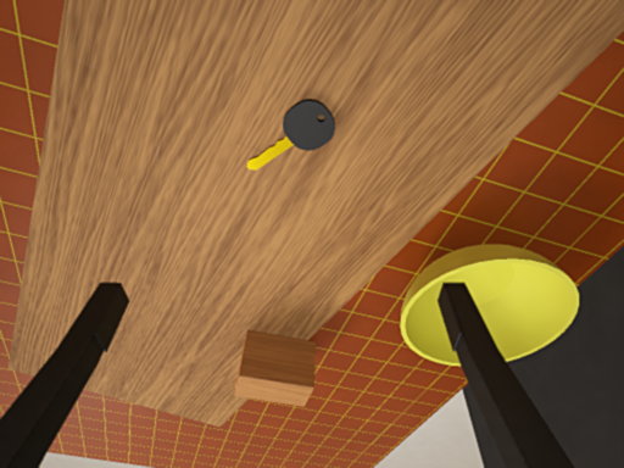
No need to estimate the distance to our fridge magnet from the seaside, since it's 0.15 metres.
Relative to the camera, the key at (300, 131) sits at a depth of 0.209 metres.
